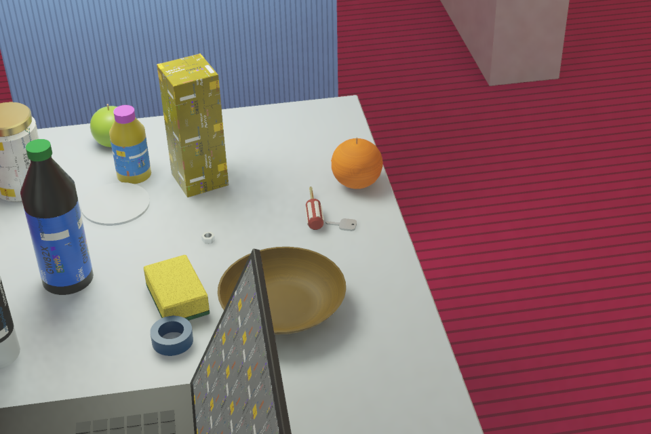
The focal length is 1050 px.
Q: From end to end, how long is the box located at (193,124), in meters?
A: It comes to about 0.2 meters.
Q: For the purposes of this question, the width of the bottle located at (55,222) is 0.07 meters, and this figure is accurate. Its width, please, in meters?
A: 0.07 meters
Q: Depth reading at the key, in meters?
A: The camera is 1.57 meters from the key.
